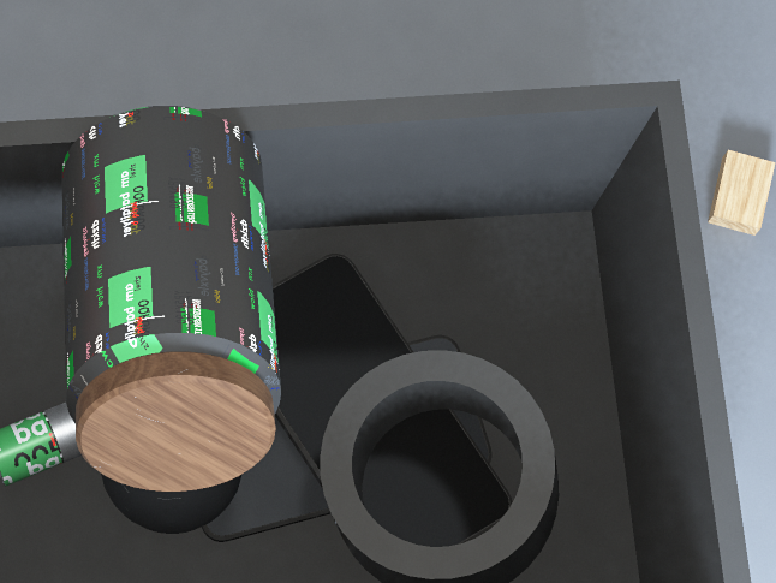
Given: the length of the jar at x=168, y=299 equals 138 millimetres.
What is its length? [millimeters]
138 millimetres.
